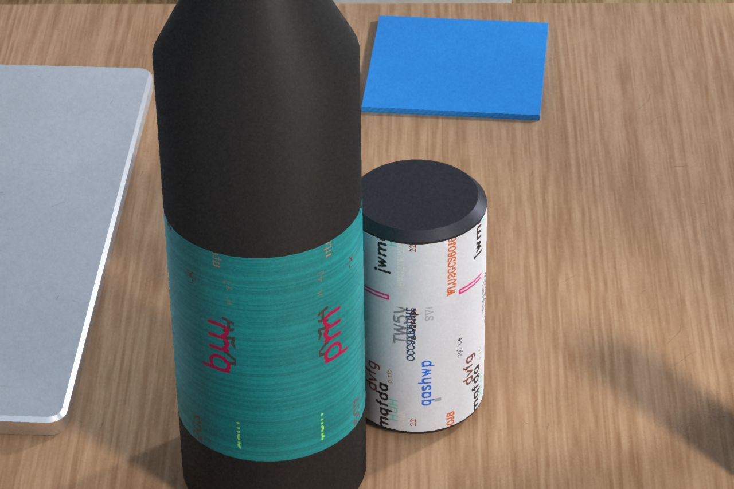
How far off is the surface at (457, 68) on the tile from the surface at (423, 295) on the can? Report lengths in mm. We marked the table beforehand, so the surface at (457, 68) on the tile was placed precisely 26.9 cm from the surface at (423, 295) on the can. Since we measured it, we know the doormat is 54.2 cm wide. 269 mm.
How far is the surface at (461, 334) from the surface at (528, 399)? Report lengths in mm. Approximately 56 mm.
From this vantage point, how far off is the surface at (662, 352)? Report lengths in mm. Approximately 993 mm.
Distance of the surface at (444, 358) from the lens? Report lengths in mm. Approximately 931 mm.
